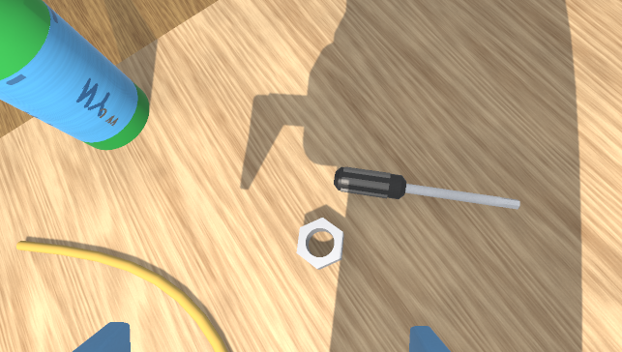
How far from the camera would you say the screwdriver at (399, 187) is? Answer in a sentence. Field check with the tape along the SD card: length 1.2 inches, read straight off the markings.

The screwdriver at (399, 187) has a depth from the camera of 8 inches.

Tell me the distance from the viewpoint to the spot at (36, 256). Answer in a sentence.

The camera is separated from the spot at (36, 256) by 9.3 inches.

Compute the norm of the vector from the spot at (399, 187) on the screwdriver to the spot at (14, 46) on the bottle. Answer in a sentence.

Between the spot at (399, 187) on the screwdriver and the spot at (14, 46) on the bottle, the distance is 8.1 inches.

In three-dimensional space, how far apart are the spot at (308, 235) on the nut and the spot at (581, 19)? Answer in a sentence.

The segment joining the spot at (308, 235) on the nut and the spot at (581, 19) has a length of 9.3 inches.

